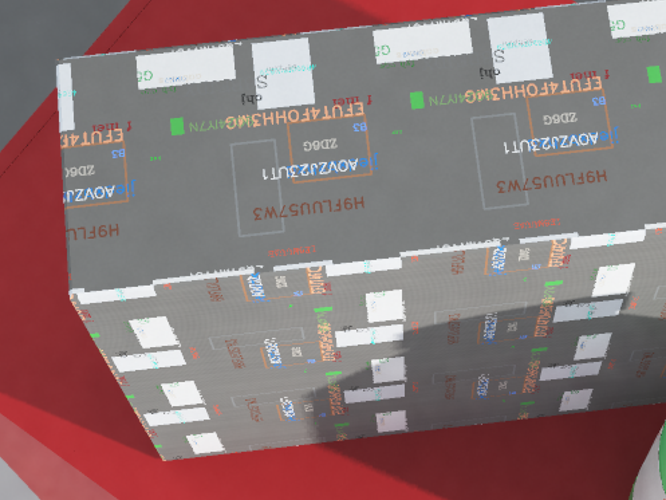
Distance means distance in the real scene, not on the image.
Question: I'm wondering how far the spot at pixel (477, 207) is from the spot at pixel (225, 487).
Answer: roughly 0.18 m

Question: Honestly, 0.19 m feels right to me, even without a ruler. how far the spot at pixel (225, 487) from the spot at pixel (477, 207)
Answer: roughly 0.18 m

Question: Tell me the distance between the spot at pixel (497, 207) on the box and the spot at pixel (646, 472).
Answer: roughly 0.126 m

